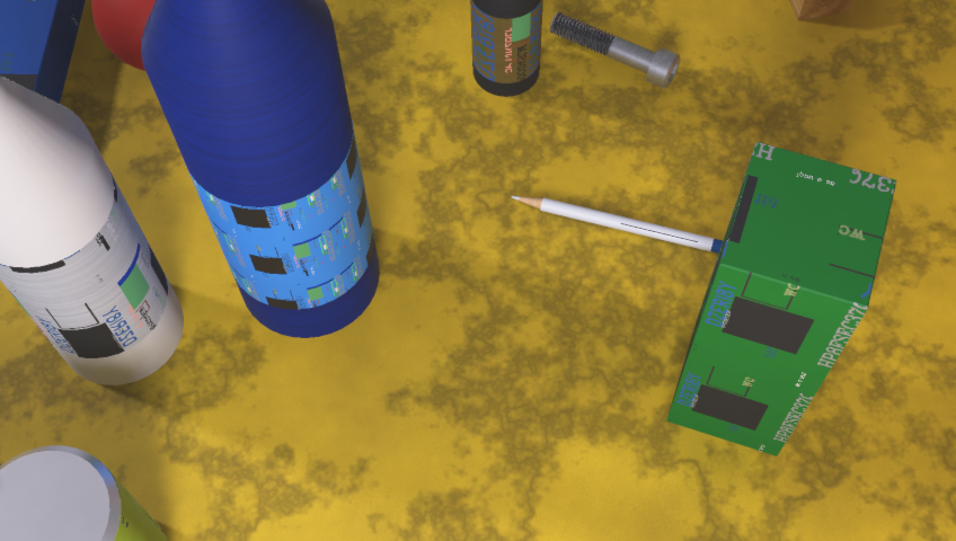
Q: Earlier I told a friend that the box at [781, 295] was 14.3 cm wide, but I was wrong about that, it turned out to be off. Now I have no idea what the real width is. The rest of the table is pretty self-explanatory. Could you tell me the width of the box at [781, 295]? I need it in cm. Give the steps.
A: Distance ≈ 53.6 cm
Endpoints: (712, 277), (856, 325)
Apparent size = √((856 - 712)² + (325 - 277)²) = 152 px
Focal length ≈ 1190 px
Physical size = distance · apparent size / focal length = 53.6 · 152 / 1190 = 6.8 cm
